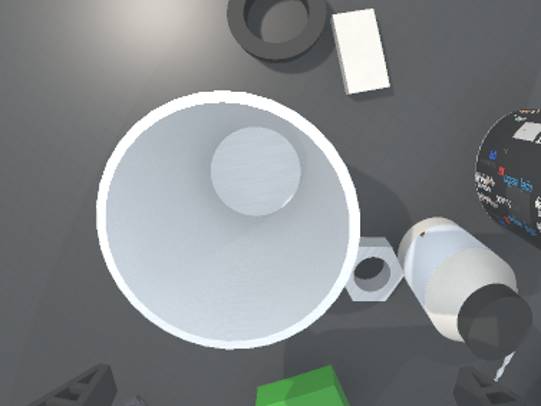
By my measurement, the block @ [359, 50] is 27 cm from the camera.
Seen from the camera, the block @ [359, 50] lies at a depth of 27 cm.
